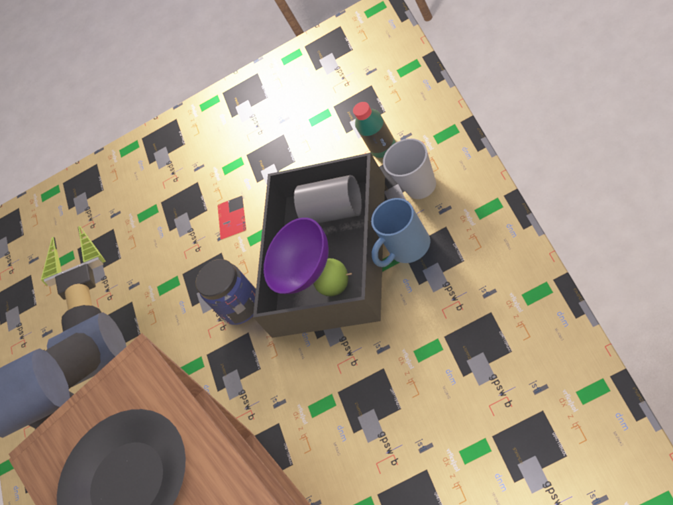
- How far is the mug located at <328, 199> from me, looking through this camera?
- The camera is 1.9 m from the mug located at <328, 199>.
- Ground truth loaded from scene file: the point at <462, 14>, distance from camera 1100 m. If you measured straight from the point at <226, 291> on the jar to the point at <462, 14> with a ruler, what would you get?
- The distance is about 1.84 m.
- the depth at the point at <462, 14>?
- Roughly 3.42 m. The 1100 m figure must have the wrong number or unit.
